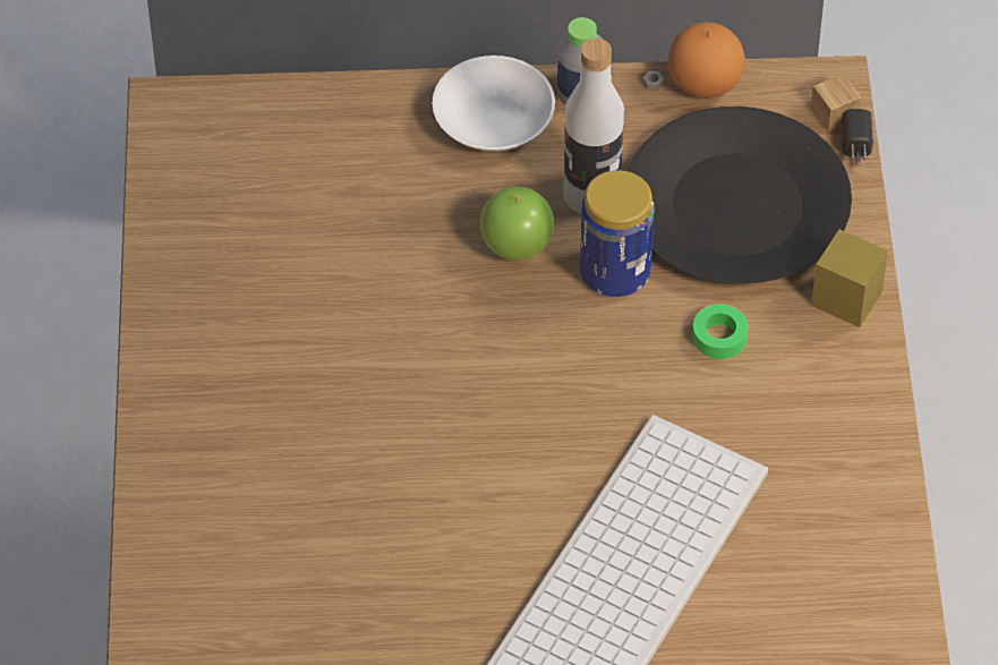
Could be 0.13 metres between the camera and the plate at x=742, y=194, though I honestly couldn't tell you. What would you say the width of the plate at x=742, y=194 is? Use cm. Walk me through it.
Depth ≈ 365.4 cm
Opposite edges: (653, 221), (841, 162)
Span in pixels = √((841 − 653)² + (221 − 162)²) = 197 px
Focal length ≈ 3490 px
Physical span = depth × span in pixels / focal length = 365.4 × 197 / 3490 = 20.6 cm
